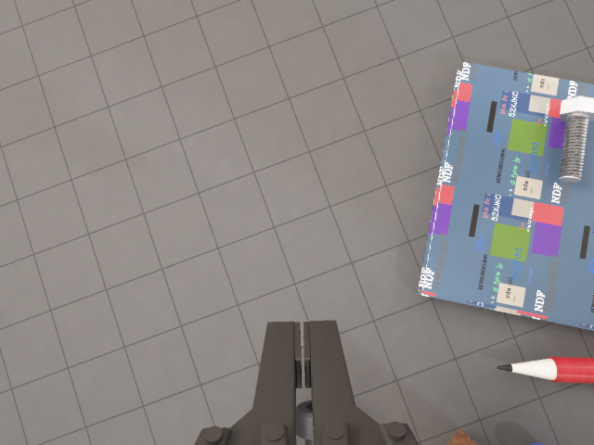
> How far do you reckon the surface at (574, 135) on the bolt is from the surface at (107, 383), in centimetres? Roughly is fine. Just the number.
28
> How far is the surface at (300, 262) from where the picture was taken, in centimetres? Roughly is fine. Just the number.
24
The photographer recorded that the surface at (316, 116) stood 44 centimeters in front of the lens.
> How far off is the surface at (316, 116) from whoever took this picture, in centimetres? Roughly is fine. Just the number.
44
